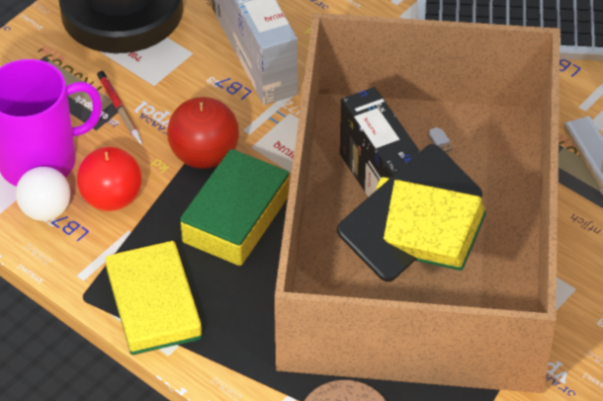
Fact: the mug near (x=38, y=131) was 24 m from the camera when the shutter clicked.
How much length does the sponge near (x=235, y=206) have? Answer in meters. 0.12 m.
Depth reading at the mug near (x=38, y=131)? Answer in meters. About 1.92 m, going by the photo. Is 24 m a typo?
